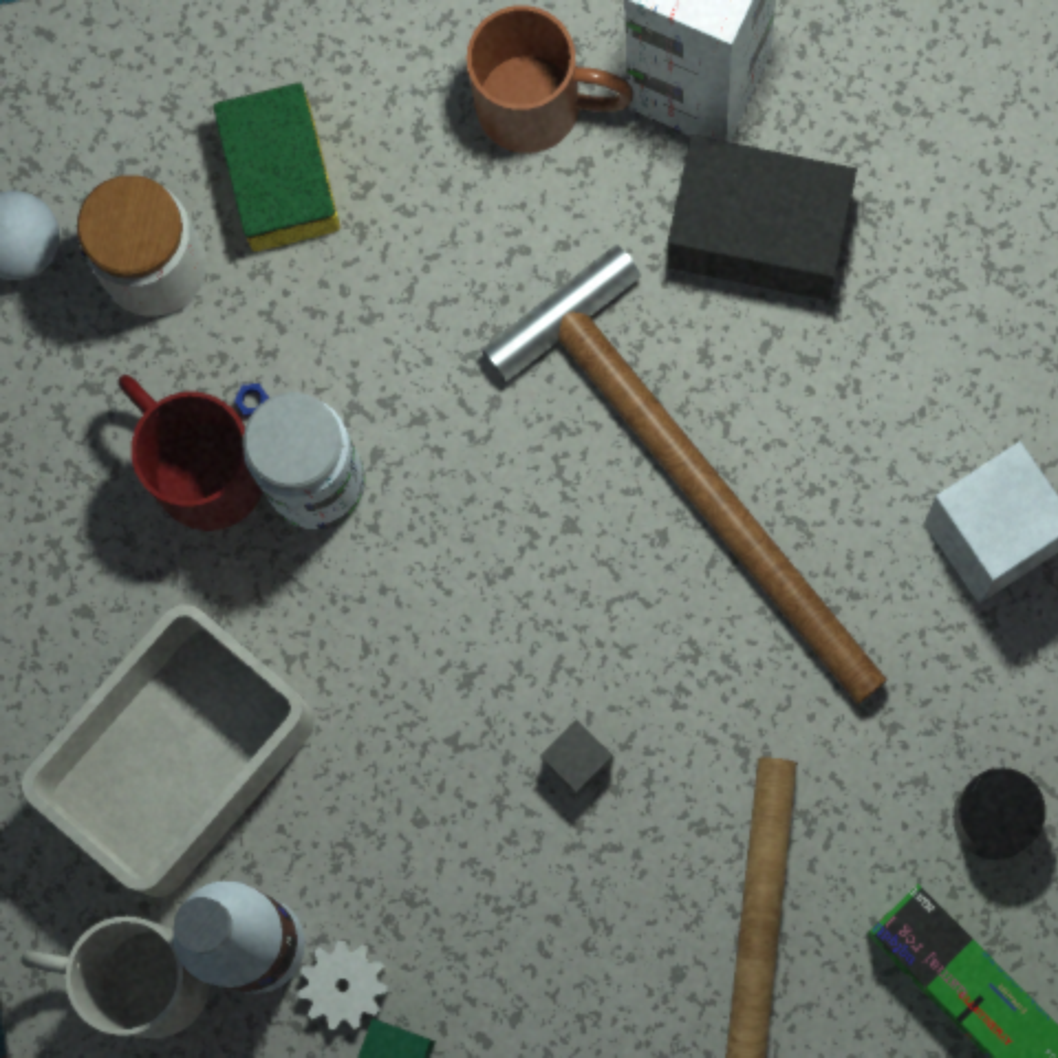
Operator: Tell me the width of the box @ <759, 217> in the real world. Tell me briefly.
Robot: 11 cm
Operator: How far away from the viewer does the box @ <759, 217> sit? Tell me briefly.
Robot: The box @ <759, 217> sits about 196 cm away.
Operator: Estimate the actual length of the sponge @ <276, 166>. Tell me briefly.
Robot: Around 10 cm long.
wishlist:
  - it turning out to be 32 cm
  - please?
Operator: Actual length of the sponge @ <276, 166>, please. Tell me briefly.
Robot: Estimated 10 cm.
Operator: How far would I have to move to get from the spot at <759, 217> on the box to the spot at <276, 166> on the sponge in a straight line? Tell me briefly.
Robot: 31 cm or so.
